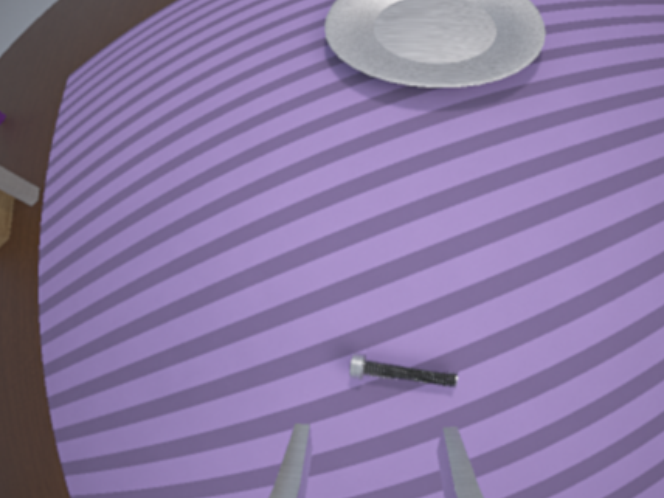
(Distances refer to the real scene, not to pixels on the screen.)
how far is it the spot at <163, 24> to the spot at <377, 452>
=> ~55.1 centimeters
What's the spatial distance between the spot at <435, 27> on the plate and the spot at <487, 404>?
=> ~30.7 centimeters
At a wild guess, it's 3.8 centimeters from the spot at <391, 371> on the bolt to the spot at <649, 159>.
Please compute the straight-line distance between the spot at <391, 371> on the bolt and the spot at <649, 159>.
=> ~25.4 centimeters
